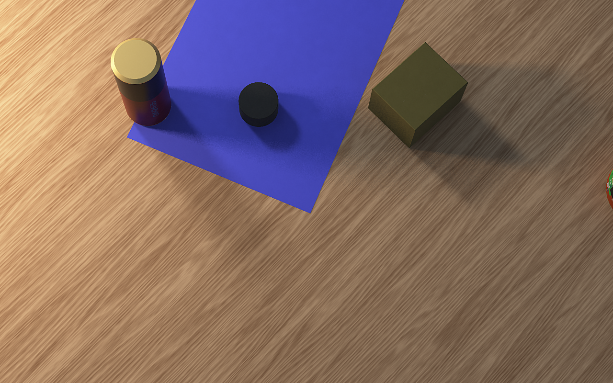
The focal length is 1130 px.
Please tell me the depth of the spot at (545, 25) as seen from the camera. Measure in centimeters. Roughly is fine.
136 cm.
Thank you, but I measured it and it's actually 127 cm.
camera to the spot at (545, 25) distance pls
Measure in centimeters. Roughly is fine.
127 cm.
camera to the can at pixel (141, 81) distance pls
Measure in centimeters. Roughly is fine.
110 cm.
